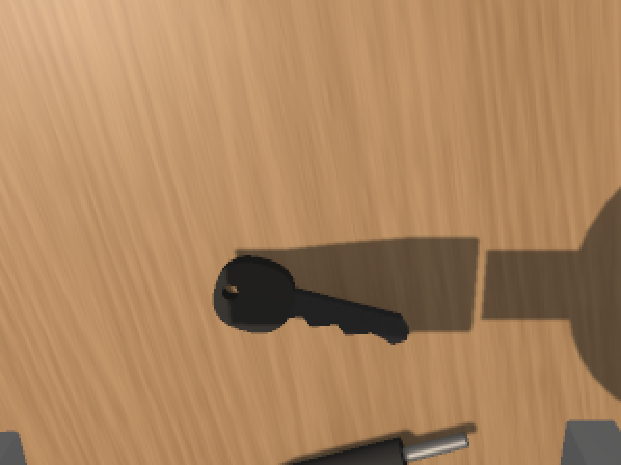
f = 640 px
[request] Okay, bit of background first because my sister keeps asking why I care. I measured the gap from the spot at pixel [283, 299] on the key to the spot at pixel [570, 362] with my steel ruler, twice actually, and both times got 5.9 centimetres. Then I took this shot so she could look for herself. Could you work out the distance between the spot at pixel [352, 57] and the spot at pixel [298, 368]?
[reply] 6.4 centimetres.
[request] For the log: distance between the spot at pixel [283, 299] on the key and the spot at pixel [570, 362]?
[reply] 5.9 centimetres.
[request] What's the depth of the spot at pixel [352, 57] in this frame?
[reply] 10.5 centimetres.
